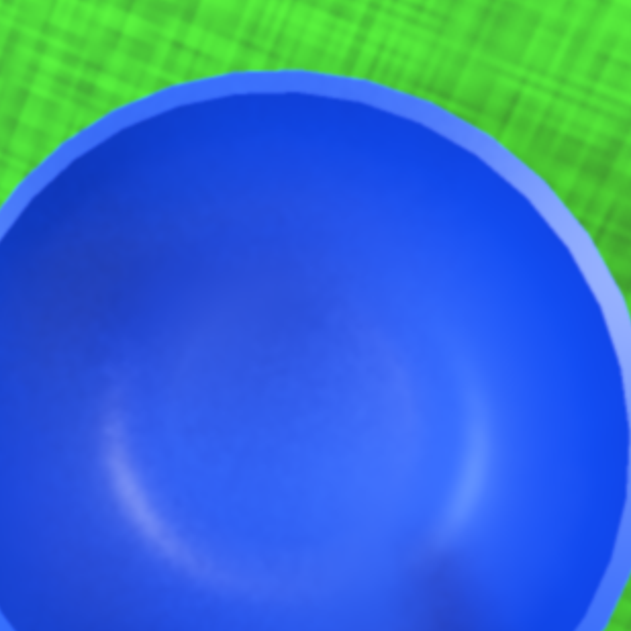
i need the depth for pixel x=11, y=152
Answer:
Its depth is about 15.8 cm.
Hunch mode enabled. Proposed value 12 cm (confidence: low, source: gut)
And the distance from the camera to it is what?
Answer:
That's 15.8 cm.
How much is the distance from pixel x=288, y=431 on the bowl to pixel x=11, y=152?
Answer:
Around 7.2 cm, point to point.
